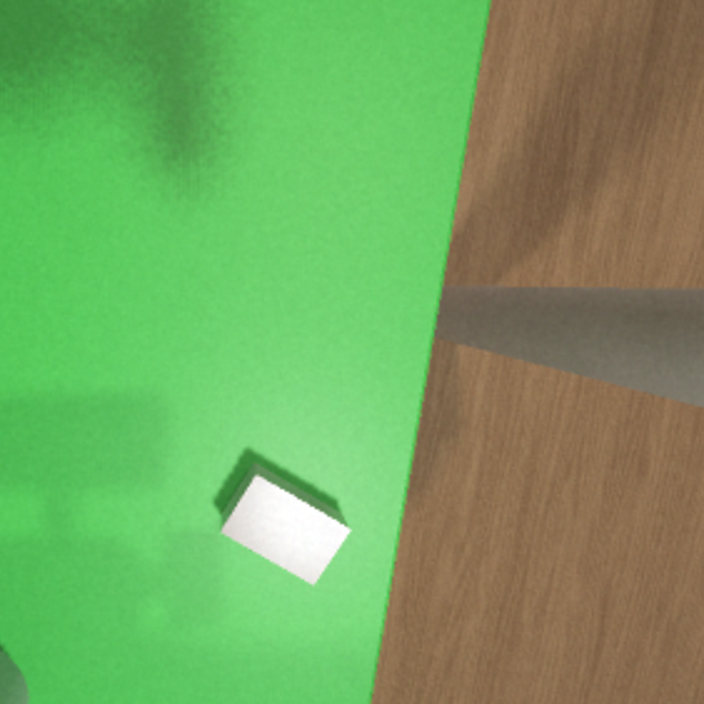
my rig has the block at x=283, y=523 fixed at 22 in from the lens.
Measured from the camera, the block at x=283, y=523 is 22 in away.
